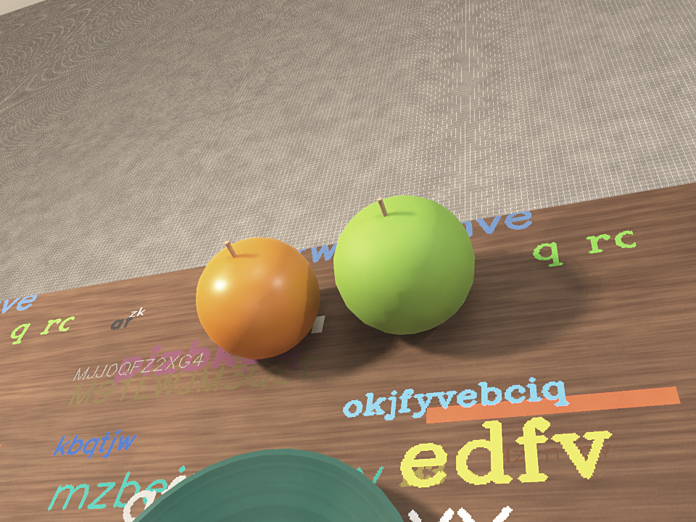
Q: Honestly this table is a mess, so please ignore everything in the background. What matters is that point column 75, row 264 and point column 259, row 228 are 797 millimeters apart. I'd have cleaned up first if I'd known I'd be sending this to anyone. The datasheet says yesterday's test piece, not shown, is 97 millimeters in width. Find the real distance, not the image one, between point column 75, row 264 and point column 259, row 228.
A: 797 millimeters
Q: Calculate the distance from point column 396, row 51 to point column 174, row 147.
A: ~1134 millimeters
